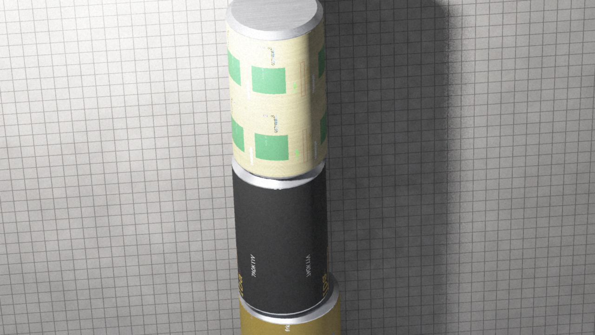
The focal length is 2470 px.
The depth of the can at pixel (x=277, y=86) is 5 feet.
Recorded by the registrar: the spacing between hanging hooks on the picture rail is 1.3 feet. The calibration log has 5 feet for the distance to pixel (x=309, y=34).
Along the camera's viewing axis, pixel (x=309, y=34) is 5 feet out.
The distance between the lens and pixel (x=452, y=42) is 5 feet.
